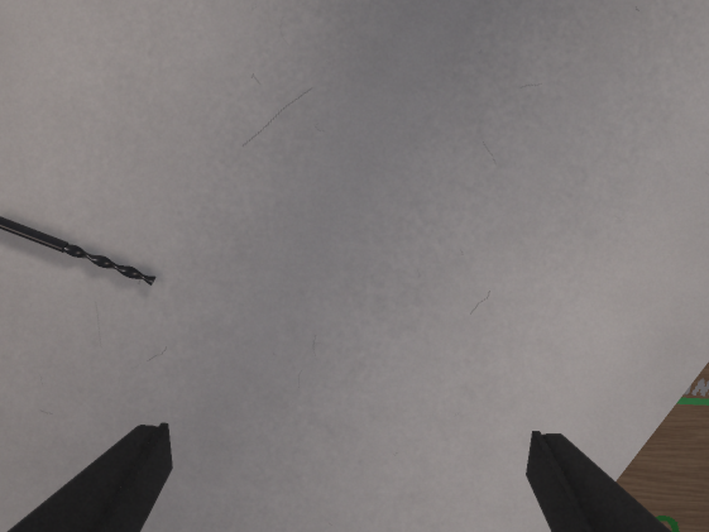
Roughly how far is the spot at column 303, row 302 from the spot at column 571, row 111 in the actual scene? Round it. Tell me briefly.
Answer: I get 12 cm.
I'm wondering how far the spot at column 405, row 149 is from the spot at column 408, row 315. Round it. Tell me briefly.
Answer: I get 7 cm.
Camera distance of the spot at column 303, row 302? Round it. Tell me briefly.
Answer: Roughly 21 cm from the viewpoint.
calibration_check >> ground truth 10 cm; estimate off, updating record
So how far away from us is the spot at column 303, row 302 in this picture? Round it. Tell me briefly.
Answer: 10 cm from the camera.
